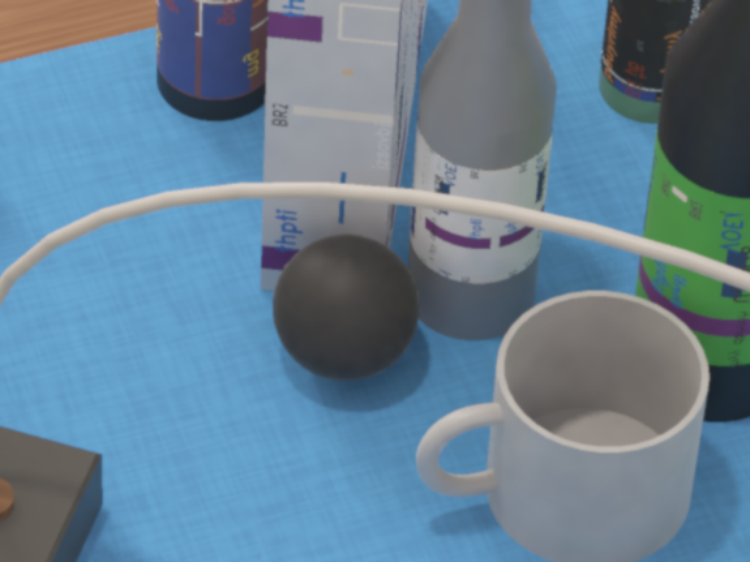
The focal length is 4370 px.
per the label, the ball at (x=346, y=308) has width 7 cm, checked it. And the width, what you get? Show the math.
True size ≈ 7.0 cm (as stated)
No estimate is needed, so the answer is 7.0 cm.
